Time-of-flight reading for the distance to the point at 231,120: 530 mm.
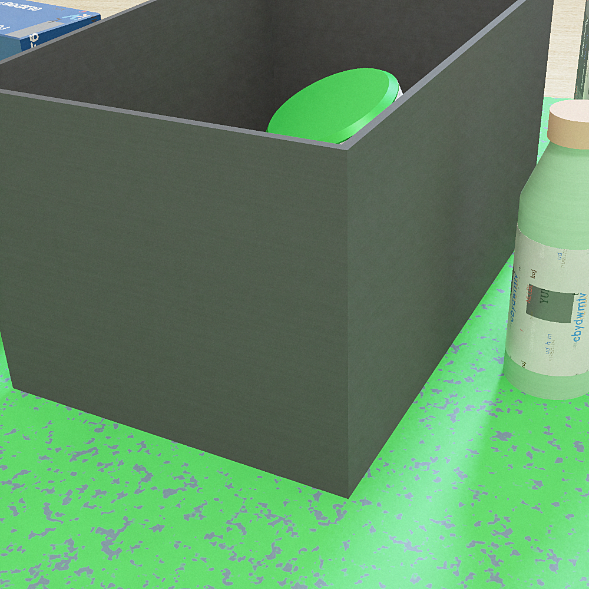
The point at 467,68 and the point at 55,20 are 194 mm apart.
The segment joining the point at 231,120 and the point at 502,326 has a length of 191 mm.
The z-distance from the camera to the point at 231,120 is 530 mm.
